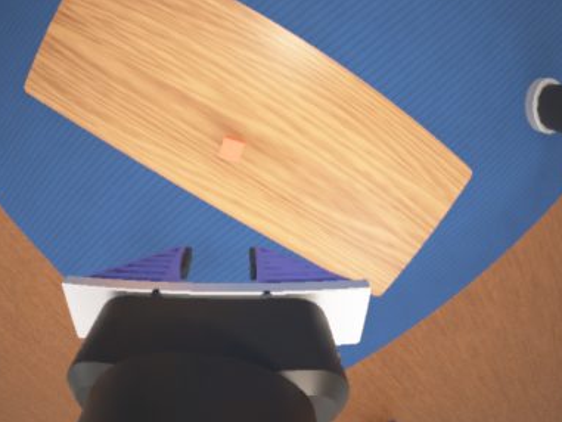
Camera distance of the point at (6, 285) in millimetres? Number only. 1230
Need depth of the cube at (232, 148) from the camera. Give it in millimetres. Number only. 418
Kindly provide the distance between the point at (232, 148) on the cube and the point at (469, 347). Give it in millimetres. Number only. 1688
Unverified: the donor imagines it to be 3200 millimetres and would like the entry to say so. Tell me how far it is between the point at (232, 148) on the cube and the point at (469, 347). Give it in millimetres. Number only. 1688
